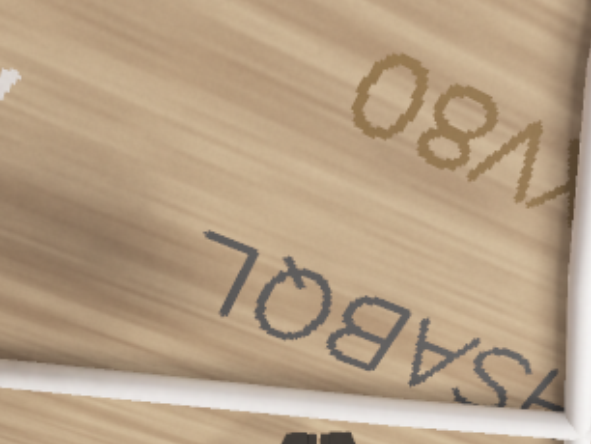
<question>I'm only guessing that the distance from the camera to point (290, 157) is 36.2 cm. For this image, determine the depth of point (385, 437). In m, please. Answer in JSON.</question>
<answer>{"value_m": 0.178}</answer>
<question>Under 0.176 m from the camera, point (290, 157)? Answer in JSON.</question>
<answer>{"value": true}</answer>
